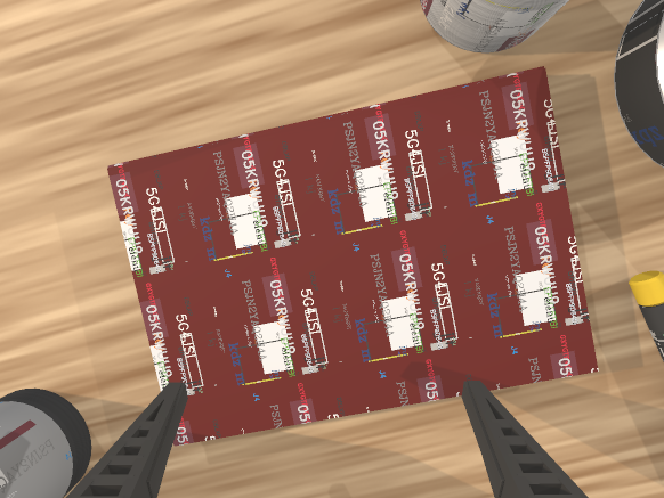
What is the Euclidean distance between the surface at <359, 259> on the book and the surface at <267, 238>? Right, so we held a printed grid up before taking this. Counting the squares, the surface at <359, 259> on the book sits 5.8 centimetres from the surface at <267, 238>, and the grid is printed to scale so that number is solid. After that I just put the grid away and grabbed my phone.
According to the information above, 5.8 centimetres.

